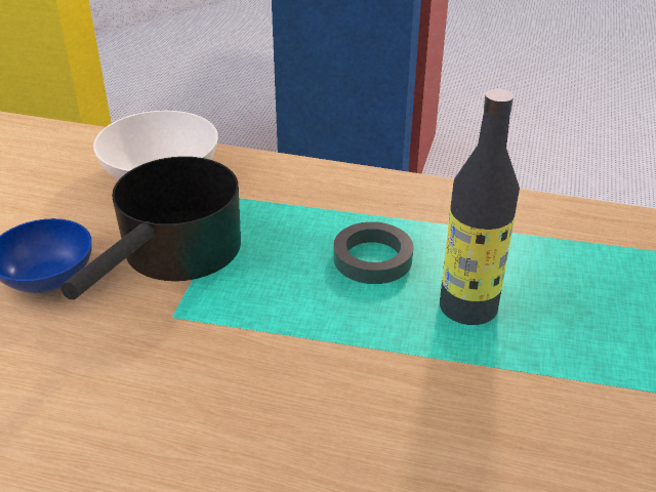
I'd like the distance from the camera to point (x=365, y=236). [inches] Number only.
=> 44.8
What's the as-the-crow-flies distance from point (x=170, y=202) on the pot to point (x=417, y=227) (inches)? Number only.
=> 14.5
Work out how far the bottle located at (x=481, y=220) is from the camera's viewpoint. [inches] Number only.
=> 35.9
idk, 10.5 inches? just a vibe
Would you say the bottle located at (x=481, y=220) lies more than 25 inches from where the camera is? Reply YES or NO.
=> YES
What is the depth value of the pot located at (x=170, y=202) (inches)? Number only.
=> 46.8
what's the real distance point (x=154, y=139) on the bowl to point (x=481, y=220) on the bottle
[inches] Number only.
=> 25.3
